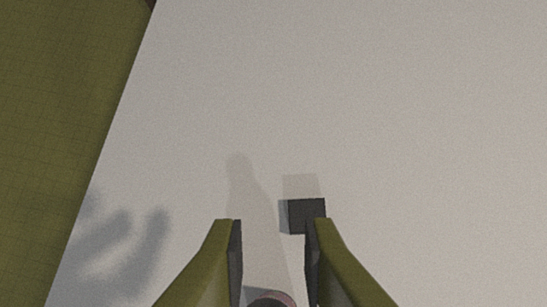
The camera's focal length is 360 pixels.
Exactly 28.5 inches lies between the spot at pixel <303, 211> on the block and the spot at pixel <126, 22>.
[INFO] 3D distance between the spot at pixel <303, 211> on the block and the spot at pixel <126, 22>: 28.5 inches
